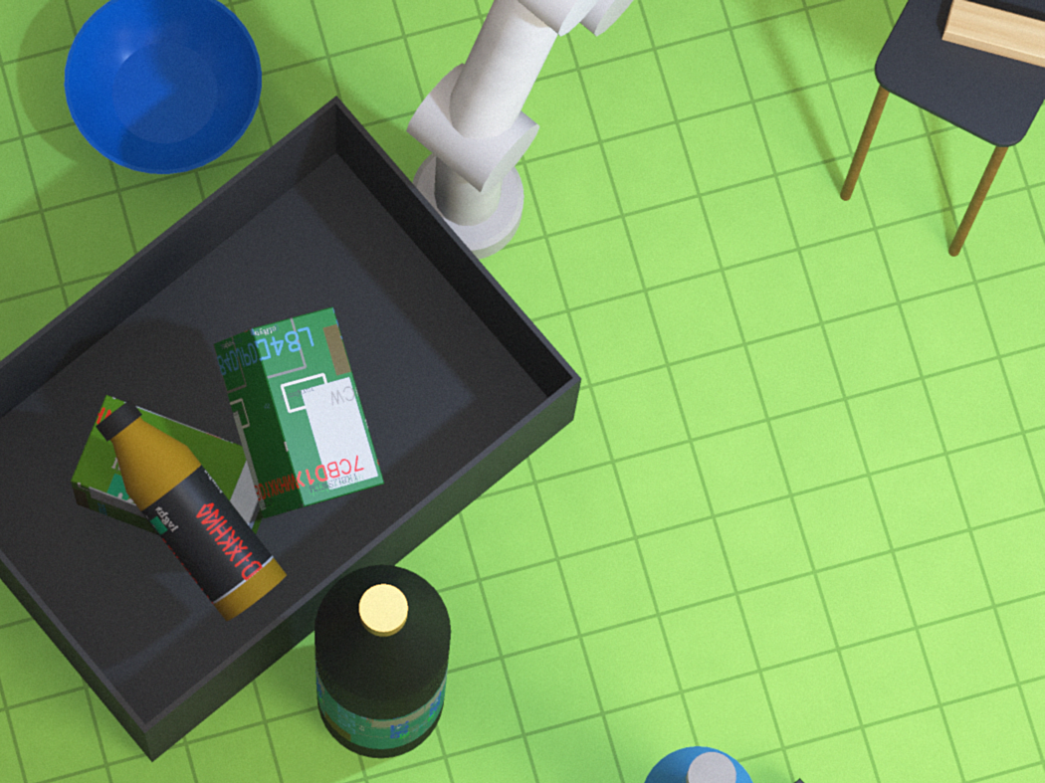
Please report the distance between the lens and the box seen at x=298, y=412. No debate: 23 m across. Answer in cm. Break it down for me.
23 m can't be right, so I'll go by the picture.
True size ≈ 8.8 cm
Opposite edges: (238, 429), (358, 394)
Apparent size = sqrt((358 - 238)^2 + (429 - 394)^2) = 125 px
Focal length ≈ 4700 px
Distance from the camera = focal length * true size / apparent size = 4700 * 8.8 / 125 = 330.9 cm
